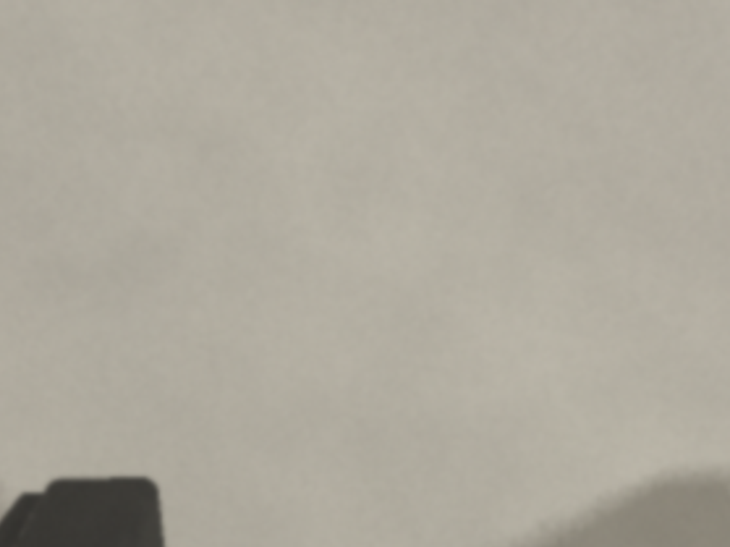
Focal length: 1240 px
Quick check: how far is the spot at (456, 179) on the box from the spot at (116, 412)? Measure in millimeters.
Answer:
40
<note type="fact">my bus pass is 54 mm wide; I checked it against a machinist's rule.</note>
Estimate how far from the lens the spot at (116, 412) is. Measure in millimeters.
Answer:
119
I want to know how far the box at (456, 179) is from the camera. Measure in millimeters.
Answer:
105
